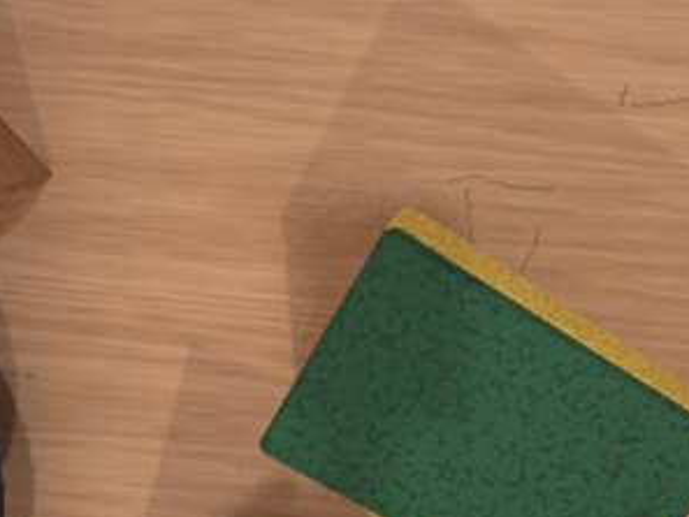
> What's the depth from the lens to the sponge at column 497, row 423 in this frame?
~148 mm
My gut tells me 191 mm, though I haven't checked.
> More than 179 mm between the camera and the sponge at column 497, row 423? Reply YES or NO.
NO
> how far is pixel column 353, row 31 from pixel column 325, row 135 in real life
~24 mm
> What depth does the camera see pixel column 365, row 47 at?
~169 mm
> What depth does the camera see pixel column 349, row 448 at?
~156 mm
